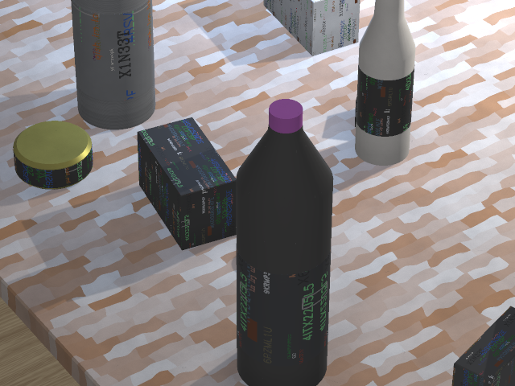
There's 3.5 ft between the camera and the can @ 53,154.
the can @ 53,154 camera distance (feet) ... 3.5
